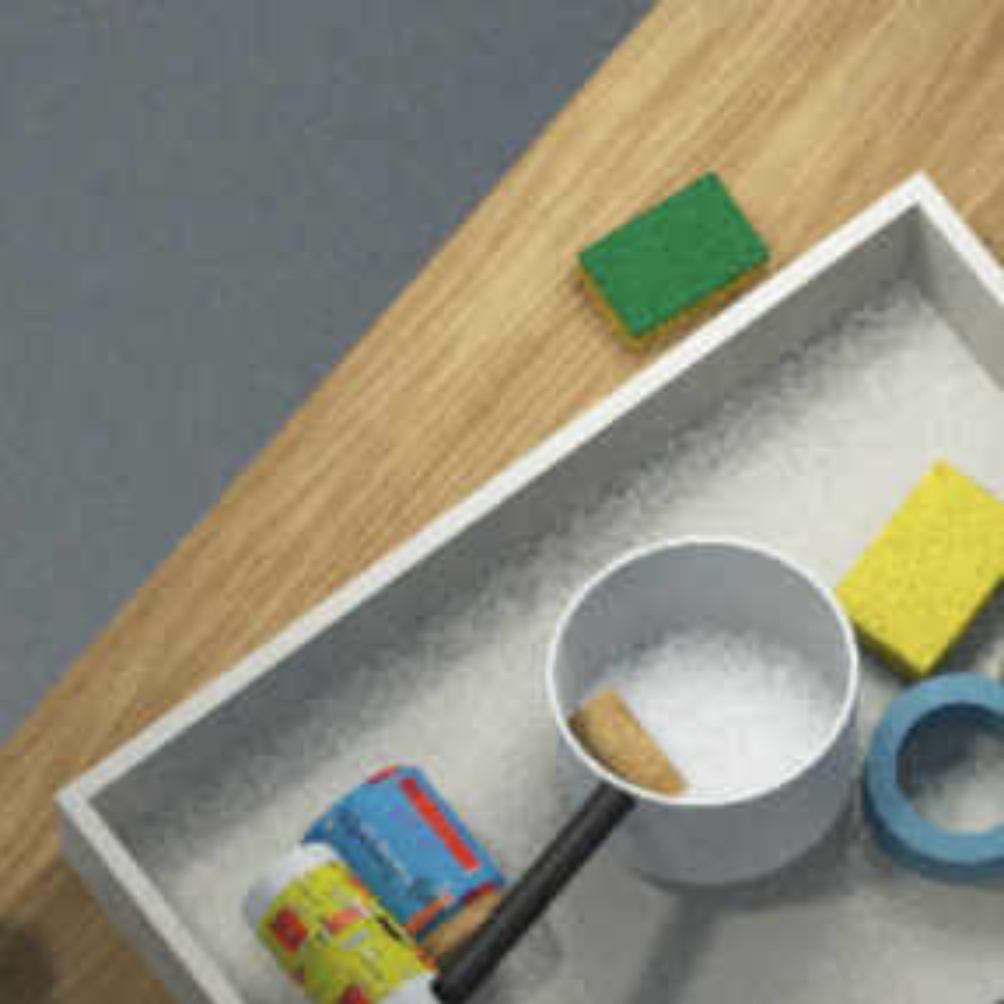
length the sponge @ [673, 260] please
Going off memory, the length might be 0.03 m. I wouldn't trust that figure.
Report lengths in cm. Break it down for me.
Depth: about 461.0 cm
Edge pixels: (601, 305), (744, 217)
Size in pixels = sqrt((744 - 601)^2 + (305 - 217)^2) = 168 px
Focal length: about 8140 px
True size = depth * size in pixels / focal length = 461.0 * 168 / 8140 = 9.5 cm
